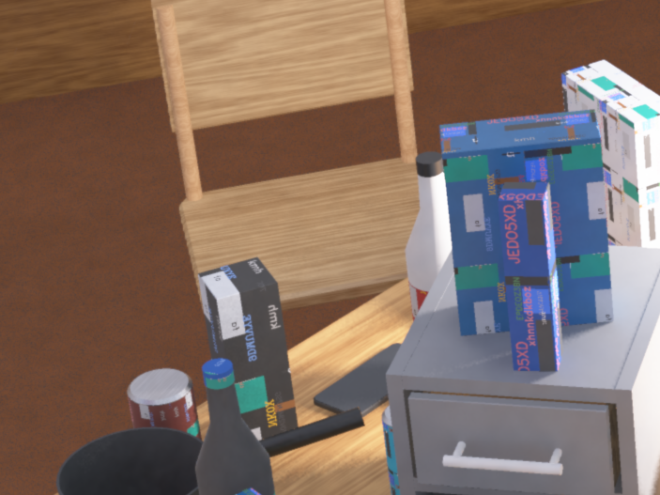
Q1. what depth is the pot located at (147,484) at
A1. The camera is 2.86 m from the pot located at (147,484).

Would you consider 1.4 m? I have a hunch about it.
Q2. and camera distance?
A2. Looks like 2.86 m.

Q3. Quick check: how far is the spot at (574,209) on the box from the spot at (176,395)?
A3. About 0.56 m, straight-line.

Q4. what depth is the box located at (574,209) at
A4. Roughly 2.53 m from the viewpoint.

